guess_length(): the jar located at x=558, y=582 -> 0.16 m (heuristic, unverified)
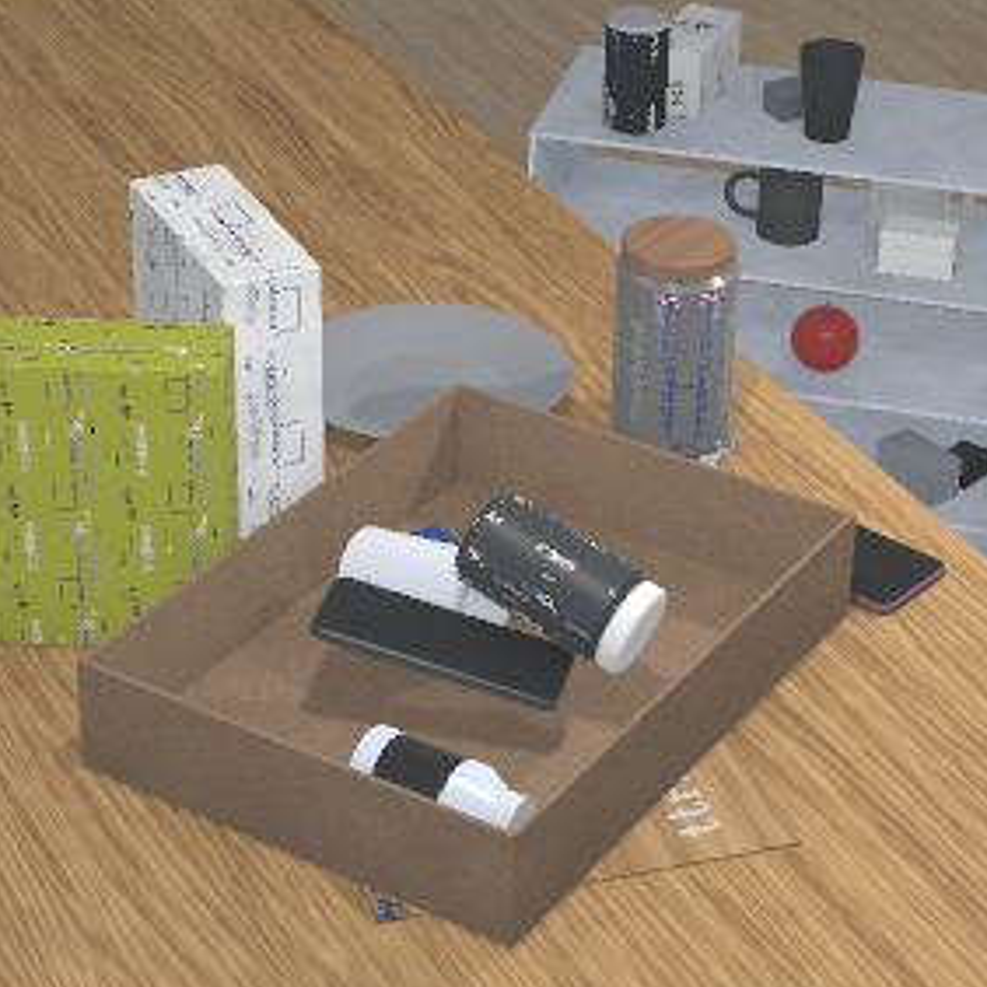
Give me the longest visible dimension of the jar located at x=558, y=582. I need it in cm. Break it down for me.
Depth ≈ 181.2 cm
Edge pixels: (470, 526), (645, 636)
Apparent size = √((645 - 470)² + (636 - 526)²) = 207 px
Focal length ≈ 3070 px
Real size = depth × apparent size / focal length = 181.2 × 207 / 3070 = 12.2 cm
